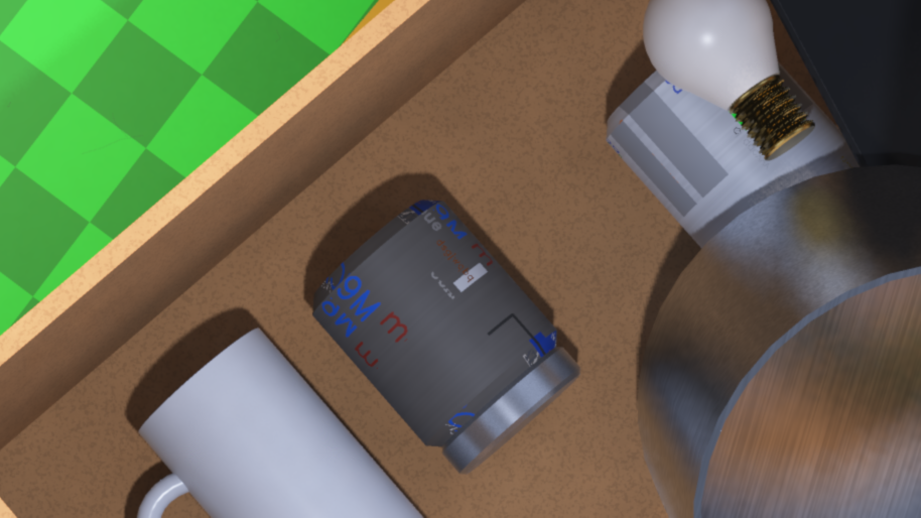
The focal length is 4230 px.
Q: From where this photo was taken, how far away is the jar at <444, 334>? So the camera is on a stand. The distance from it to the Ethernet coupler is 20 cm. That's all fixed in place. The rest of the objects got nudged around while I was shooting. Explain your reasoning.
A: Actual size ~ 9.9 cm
Edges: (364, 242), (524, 425)
Apparent size = sqrt((524 - 364)**2 + (425 - 242)**2) = 243 px
Depth = focal length * actual size / apparent size = 4230 * 9.9 / 243 = 172.3 cm
